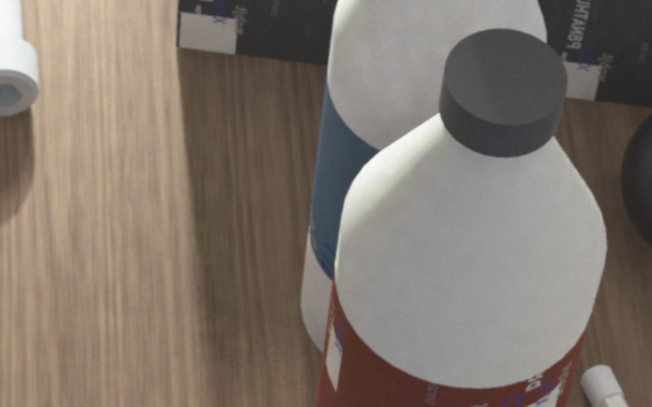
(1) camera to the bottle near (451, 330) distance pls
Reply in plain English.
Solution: That's 689 millimeters.
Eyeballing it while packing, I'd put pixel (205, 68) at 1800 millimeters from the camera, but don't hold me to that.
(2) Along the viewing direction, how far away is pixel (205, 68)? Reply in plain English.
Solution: About 928 millimeters from the camera.
